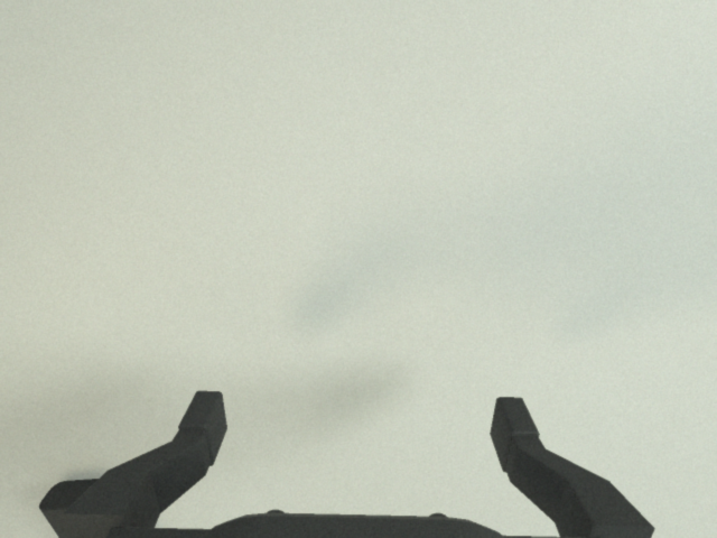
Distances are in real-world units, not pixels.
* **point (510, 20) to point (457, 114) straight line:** 3cm
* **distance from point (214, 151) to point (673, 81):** 14cm
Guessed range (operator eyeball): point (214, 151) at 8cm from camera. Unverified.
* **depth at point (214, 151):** 14cm
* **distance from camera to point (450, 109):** 13cm
